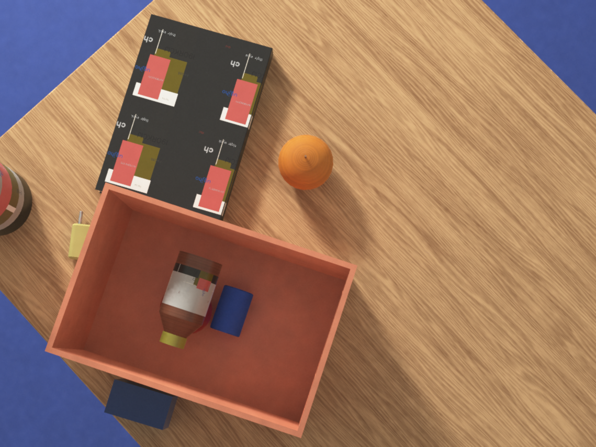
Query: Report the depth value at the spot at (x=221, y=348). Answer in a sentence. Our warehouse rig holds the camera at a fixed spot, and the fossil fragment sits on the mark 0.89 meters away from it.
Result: I'd estimate 1.37 meters.
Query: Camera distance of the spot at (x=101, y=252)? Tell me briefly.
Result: 1.29 meters.
